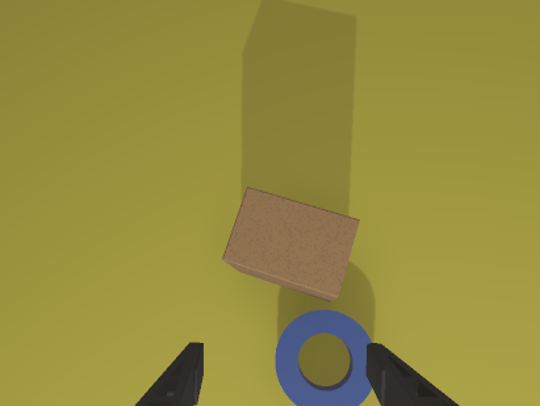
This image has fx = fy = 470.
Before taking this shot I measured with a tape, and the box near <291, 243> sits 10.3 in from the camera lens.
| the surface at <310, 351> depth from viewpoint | 12.8 in |
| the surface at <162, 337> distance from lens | 13.2 in |
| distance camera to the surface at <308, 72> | 14.7 in |
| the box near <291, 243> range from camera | 10.3 in |
